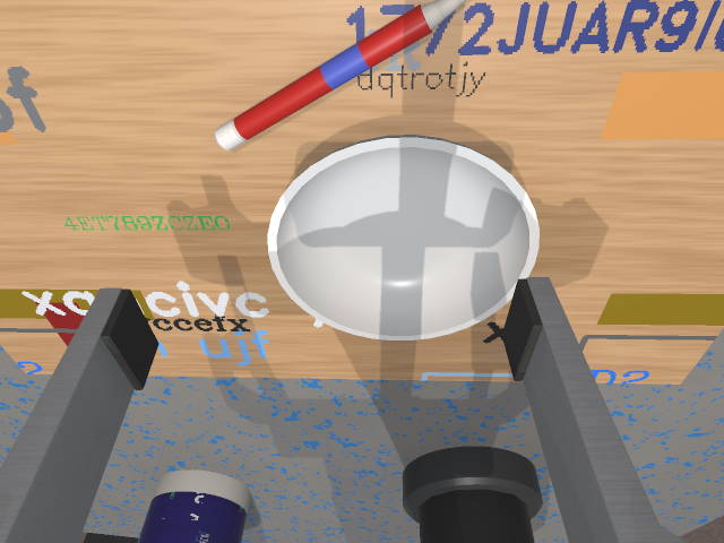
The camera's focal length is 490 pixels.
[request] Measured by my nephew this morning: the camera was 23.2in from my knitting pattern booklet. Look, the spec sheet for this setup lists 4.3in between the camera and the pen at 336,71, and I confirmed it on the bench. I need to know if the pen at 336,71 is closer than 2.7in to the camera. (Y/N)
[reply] N.
